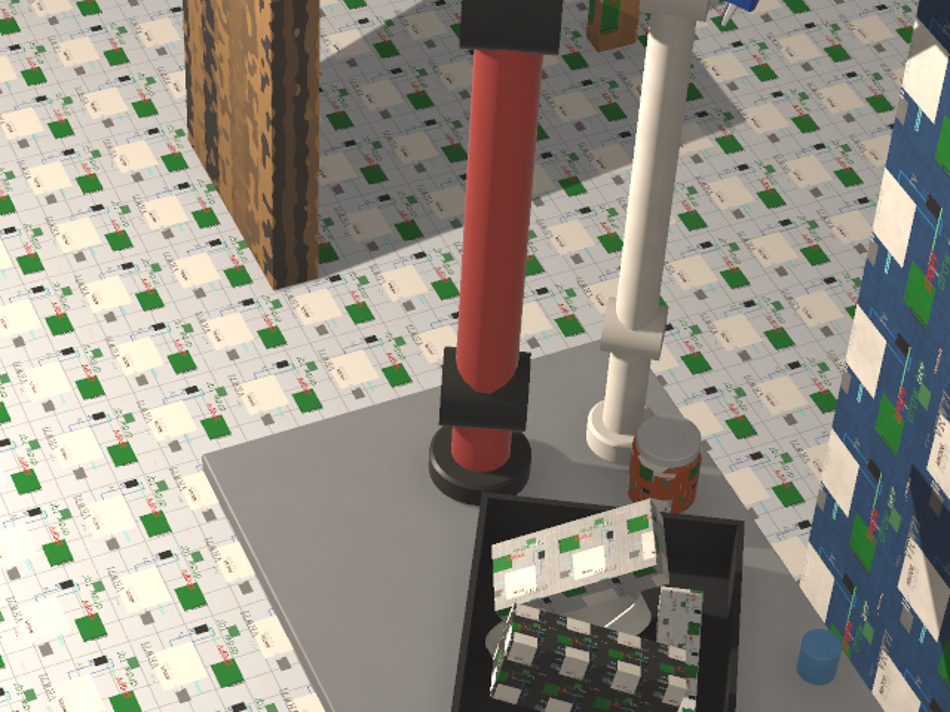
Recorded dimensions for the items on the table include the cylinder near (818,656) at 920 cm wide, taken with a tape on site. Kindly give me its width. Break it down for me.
920 cm can't be right, so I'll go by the picture.
Distance ≈ 296.1 cm
Endpoints: (799, 651), (838, 661)
Size in the image = √((838 − 799)² + (661 − 651)²) = 40 px
Focal length ≈ 2690 px
Physical size = distance × size in the image / focal length = 296.1 × 40 / 2690 = 4.4 cm
